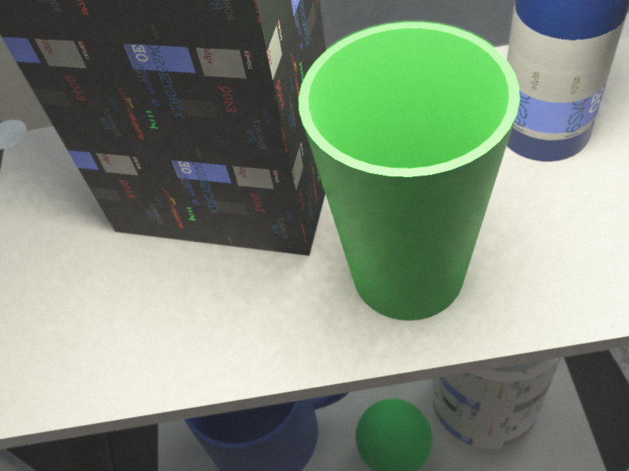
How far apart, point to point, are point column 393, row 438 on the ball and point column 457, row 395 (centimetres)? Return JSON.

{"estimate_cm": 5.6}

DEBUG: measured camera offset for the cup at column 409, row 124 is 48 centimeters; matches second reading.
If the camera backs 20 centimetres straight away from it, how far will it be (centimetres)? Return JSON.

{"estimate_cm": 68}

